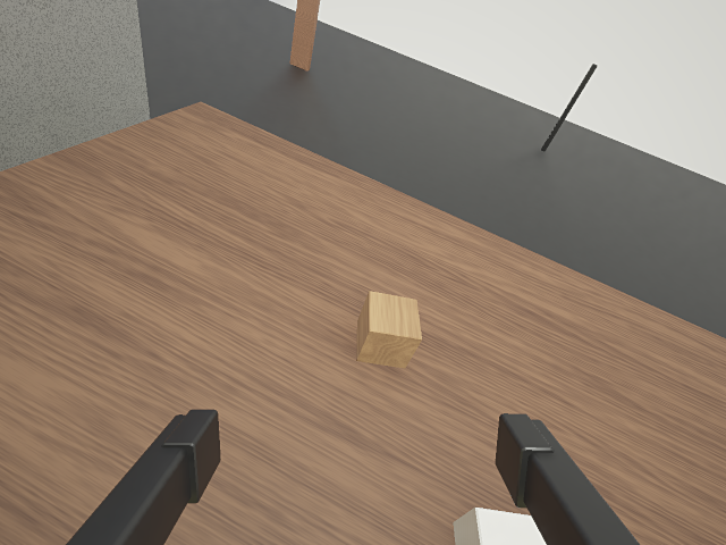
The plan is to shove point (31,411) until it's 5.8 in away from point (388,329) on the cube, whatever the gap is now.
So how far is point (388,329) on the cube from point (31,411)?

7.2 in

